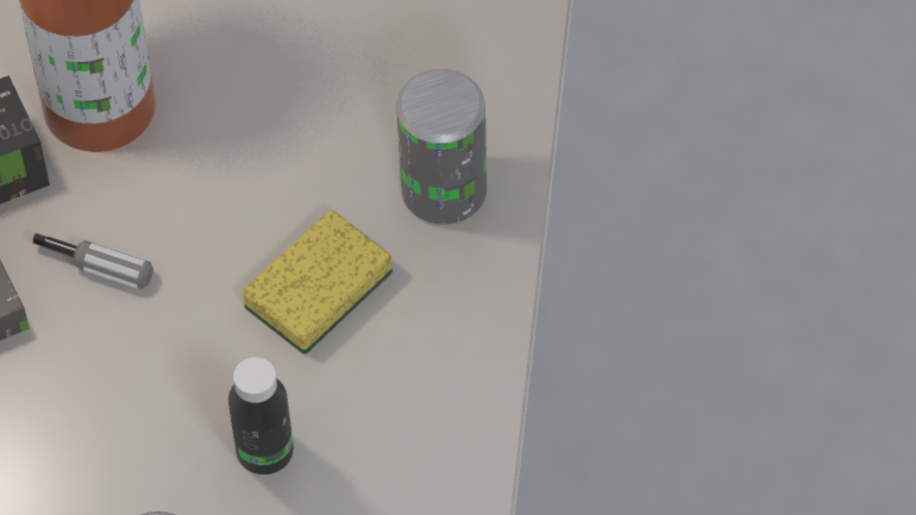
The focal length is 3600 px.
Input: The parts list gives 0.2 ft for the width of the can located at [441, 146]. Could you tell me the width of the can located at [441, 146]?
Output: 0.2 ft.
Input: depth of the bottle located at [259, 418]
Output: 8 ft.
